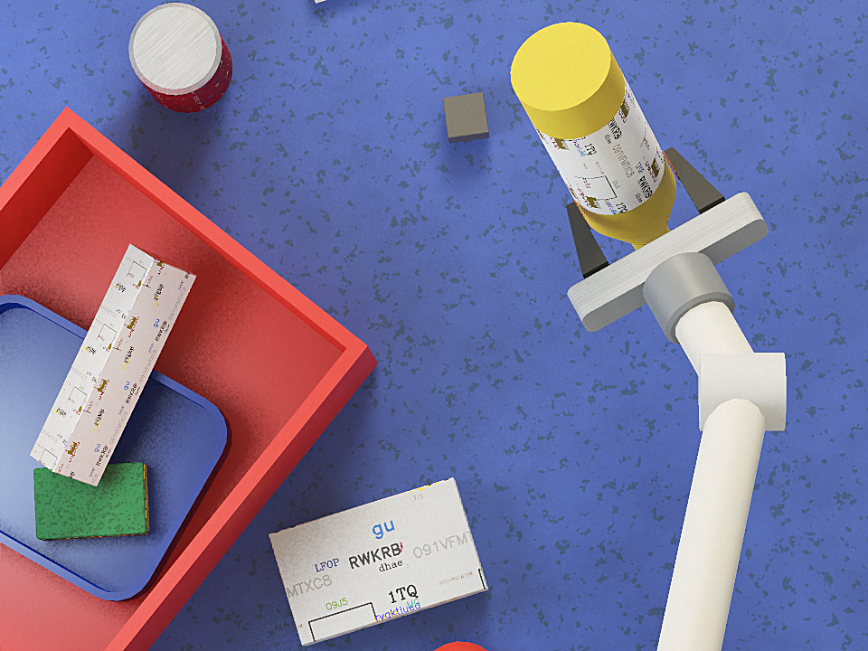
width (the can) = 0.07 m
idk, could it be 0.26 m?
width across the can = 0.07 m
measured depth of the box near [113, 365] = 3.16 m
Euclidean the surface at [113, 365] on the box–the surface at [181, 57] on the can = 0.25 m
